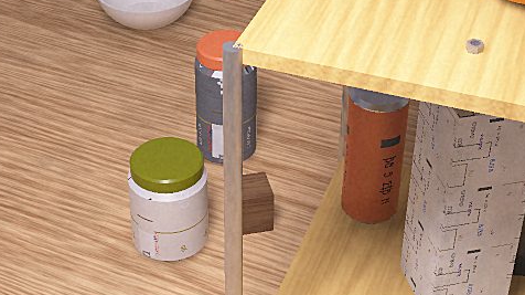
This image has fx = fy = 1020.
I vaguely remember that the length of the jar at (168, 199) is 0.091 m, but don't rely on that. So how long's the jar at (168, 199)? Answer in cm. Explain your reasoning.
Depth ~ 90.4 cm
Opposite edges: (165, 137), (170, 259)
Span in the image = sqrt((170 - 165)**2 + (259 - 137)**2) = 122 px
Physical span = depth * span in the image / focal length = 90.4 * 122 / 1020 = 10.8 cm
